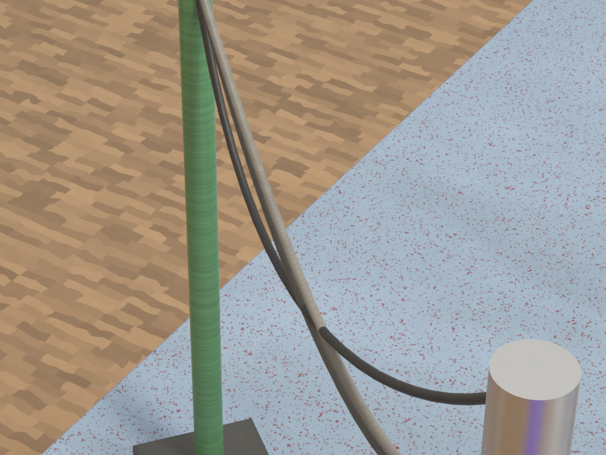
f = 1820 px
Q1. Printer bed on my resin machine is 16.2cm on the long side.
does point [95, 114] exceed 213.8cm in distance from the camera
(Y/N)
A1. Y

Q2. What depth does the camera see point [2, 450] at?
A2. 232.2cm

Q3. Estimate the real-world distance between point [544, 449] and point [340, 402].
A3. 53cm

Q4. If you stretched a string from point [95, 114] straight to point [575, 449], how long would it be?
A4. 202.7cm

